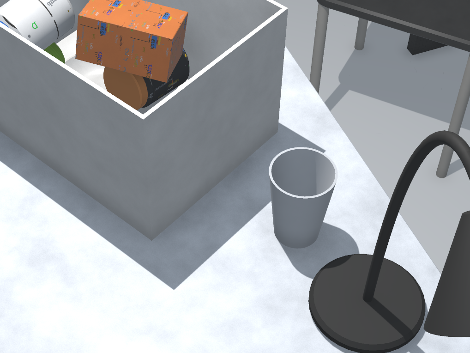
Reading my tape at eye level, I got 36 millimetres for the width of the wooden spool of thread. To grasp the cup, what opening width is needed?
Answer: 74 millimetres.
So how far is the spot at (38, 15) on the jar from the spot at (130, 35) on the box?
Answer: 133 millimetres.
